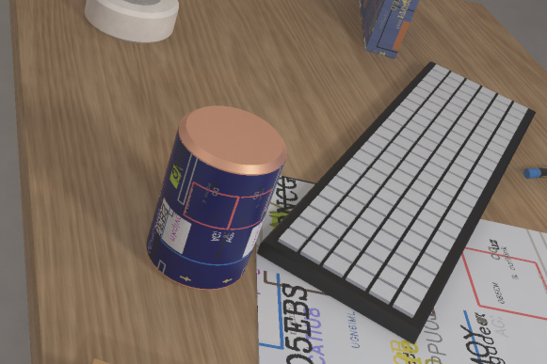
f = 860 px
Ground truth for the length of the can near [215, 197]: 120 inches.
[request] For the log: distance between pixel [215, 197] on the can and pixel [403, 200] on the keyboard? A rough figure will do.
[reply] 9 inches
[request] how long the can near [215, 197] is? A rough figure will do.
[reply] Roughly 5 inches. The 120 inches figure must have the wrong number or unit.
